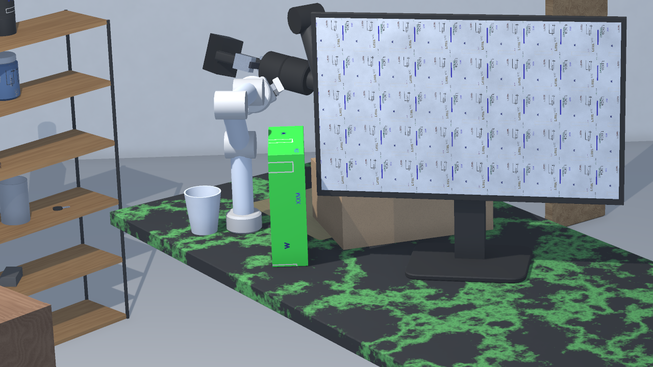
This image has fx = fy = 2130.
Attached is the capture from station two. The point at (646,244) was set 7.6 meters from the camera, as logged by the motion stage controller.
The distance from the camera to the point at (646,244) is 7.6 meters.
